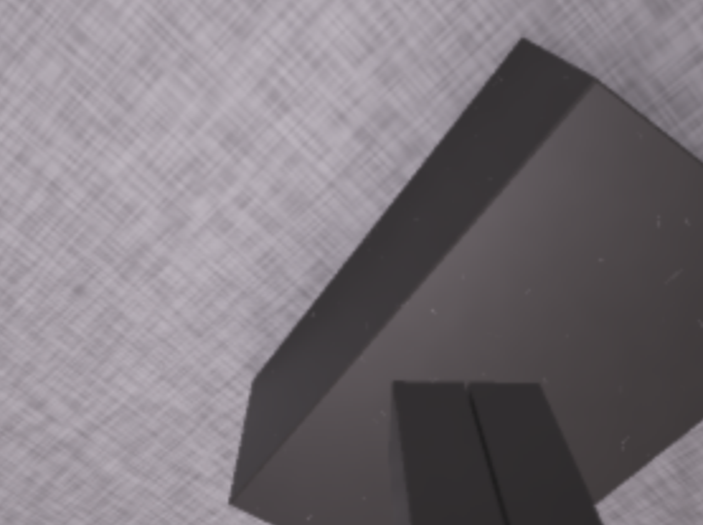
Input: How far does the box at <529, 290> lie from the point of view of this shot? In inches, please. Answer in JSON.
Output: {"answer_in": 7.4}
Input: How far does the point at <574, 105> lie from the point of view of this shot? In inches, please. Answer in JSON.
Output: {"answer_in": 6.4}
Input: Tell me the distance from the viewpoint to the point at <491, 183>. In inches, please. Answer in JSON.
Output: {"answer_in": 7.1}
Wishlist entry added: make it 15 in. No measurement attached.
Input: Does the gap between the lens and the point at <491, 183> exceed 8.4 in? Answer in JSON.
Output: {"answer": false}
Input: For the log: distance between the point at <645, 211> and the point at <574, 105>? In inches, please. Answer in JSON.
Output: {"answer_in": 1.5}
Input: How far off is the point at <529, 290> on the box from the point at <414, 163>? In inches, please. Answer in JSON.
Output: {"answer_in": 3.1}
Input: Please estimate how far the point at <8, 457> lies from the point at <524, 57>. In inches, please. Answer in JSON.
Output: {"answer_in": 11.9}
